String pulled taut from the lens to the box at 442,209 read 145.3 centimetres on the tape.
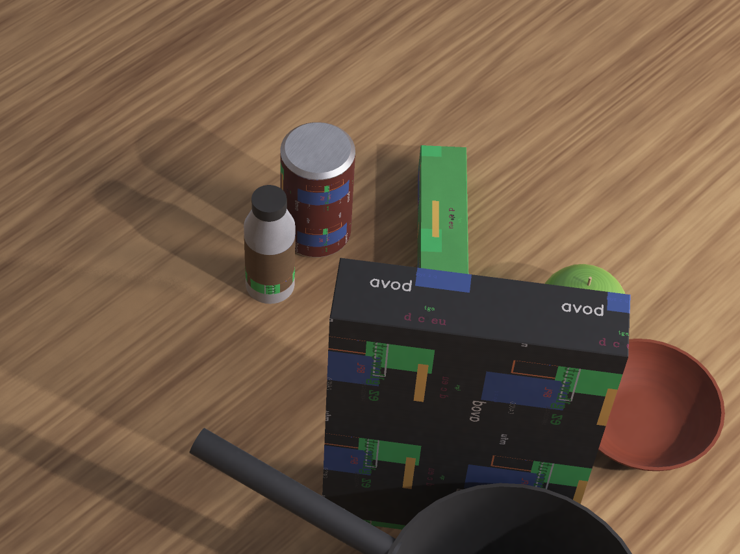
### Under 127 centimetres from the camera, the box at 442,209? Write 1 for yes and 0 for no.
0

